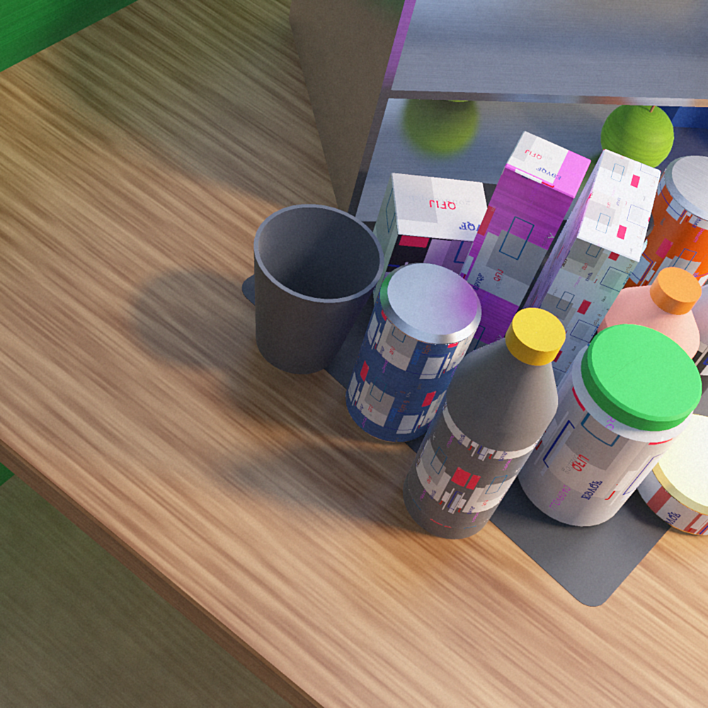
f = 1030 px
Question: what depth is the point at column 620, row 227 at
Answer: 0.63 metres

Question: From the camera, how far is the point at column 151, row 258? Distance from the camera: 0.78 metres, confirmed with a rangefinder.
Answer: 0.78 metres

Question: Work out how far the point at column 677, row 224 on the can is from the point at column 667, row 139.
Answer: 0.15 metres

